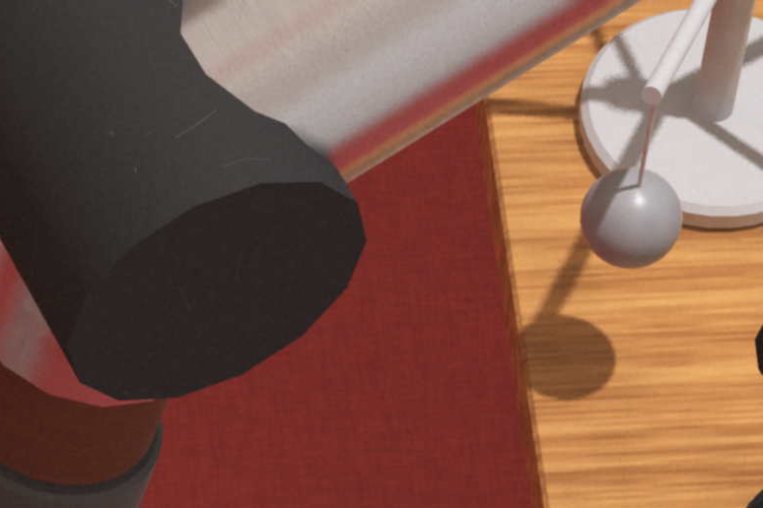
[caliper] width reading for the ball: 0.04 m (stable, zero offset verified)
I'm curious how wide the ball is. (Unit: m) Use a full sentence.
The width of the ball is 0.04 m.
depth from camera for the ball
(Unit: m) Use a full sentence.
The camera sees the ball at a depth of 2.12 m.
